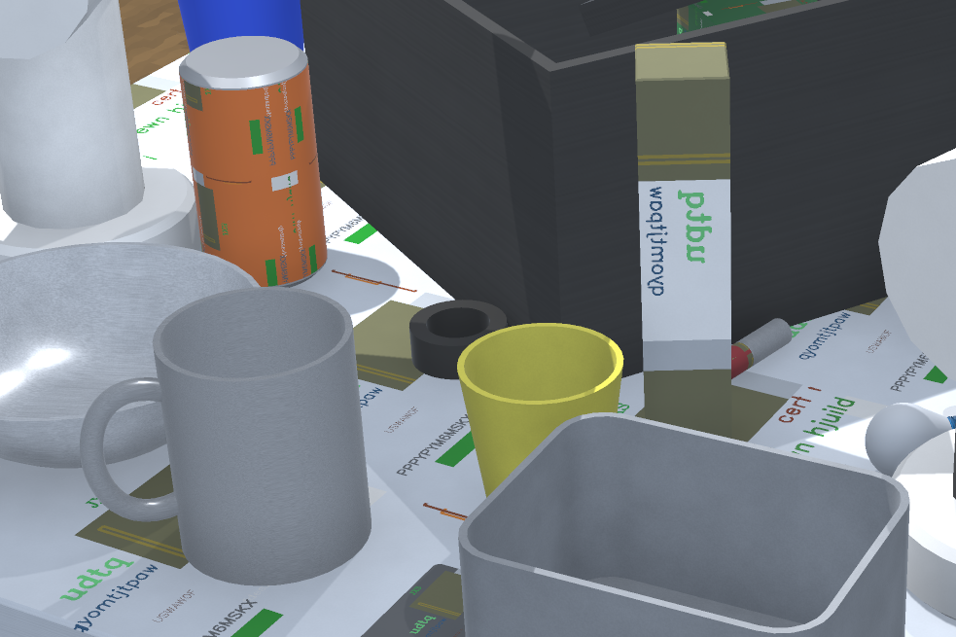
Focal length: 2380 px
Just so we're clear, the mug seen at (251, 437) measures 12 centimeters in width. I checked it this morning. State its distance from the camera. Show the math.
True span: about 12.0 cm (as stated)
Edges: (79, 453), (362, 427)
Apparent span = sqrt((362 - 79)^2 + (453 - 427)^2) = 284 px
Distance = focal length * true span / apparent span = 2380 * 12.0 / 284 = 100.6 cm
